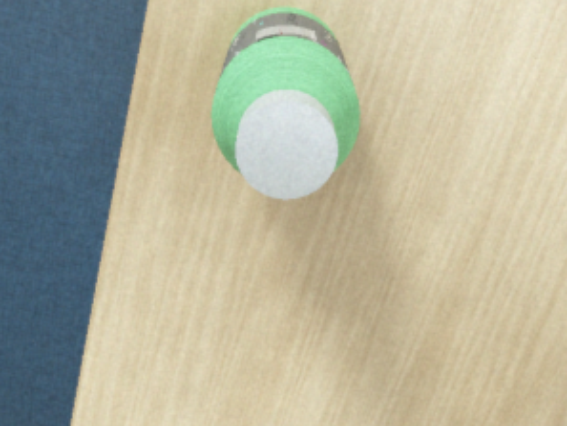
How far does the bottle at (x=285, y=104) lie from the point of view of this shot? approximately 218 mm
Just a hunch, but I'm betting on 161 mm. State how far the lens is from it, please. approximately 218 mm
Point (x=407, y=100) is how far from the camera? approximately 330 mm
